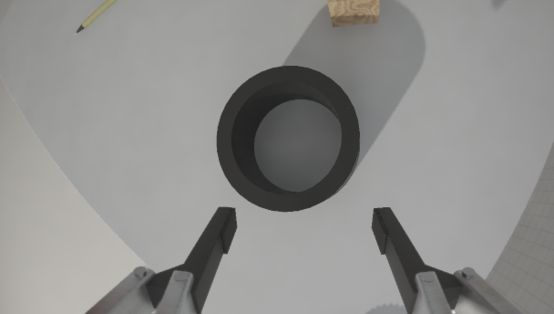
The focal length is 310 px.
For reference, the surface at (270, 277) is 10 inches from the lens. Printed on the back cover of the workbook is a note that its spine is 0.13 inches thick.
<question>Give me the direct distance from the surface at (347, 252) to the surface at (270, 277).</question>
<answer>2.7 inches</answer>
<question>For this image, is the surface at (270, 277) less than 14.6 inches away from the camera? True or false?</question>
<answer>true</answer>
